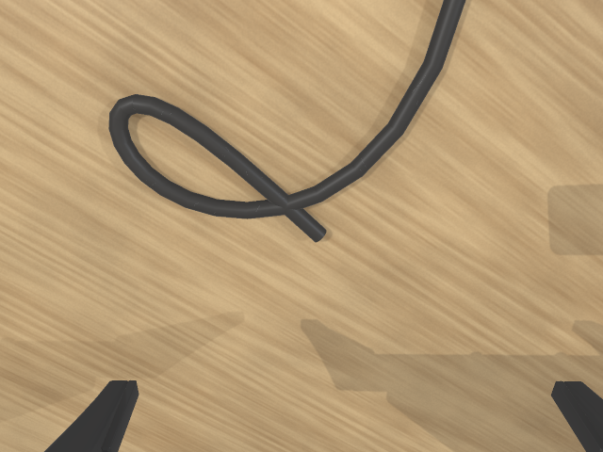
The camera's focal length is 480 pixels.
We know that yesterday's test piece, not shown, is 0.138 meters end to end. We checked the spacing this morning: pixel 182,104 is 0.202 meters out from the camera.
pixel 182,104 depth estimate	0.202 meters
